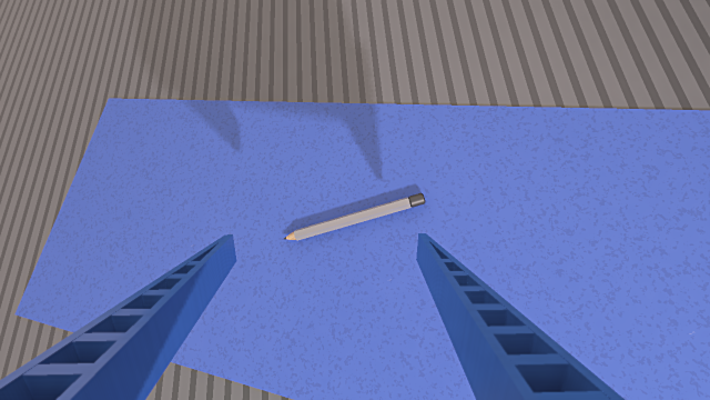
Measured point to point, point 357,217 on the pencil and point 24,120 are 42.8 centimetres apart.
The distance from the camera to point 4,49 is 38.4 centimetres.
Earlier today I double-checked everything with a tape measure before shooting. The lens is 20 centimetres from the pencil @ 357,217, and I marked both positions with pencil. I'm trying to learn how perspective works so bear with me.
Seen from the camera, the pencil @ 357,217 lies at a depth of 20 centimetres.
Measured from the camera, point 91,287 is 24.1 centimetres away.
